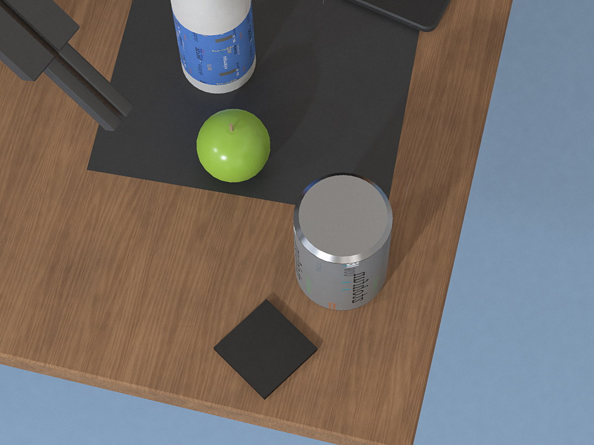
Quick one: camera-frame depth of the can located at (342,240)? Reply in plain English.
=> The distance from the camera to the can located at (342,240) is 43.8 inches.
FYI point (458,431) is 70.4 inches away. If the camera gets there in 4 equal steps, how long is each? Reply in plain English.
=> That would be 17.6 inches.
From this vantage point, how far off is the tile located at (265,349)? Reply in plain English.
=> Relative to the camera, the tile located at (265,349) sits at a depth of 46.9 inches.
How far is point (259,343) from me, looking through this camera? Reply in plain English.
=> Point (259,343) has a depth from the camera of 47 inches.
